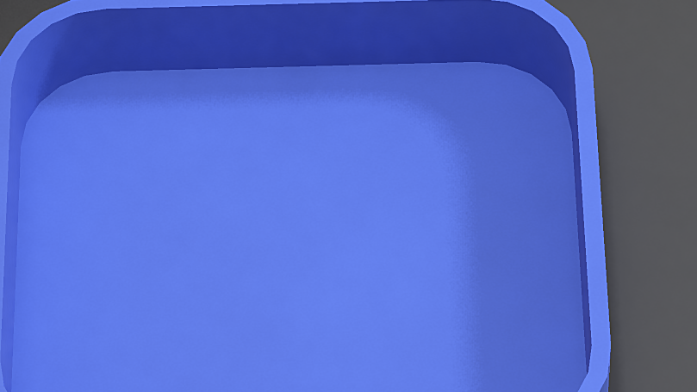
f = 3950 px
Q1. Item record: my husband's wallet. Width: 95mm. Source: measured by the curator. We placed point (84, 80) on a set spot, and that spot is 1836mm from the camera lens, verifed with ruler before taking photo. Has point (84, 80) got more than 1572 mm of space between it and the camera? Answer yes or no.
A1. Yes.

